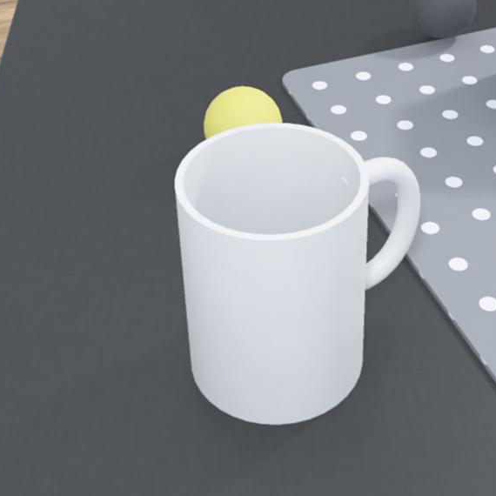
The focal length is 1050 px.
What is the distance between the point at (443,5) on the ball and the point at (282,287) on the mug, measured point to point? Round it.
0.32 meters
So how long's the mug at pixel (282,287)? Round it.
0.12 meters
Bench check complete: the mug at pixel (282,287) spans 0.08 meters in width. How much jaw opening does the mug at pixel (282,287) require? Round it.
0.08 meters
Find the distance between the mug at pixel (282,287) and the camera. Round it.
0.38 meters
